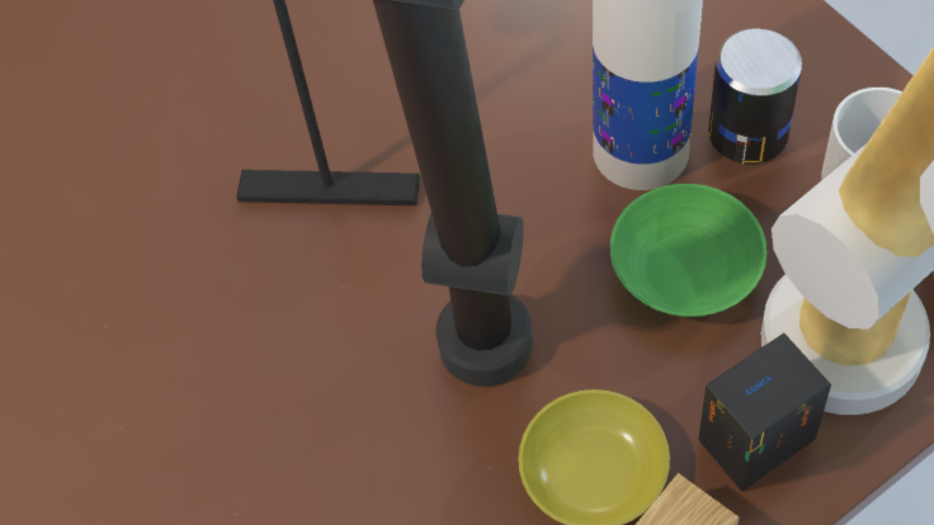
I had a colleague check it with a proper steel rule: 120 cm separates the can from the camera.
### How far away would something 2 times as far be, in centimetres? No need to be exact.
240

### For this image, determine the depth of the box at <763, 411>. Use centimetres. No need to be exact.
105

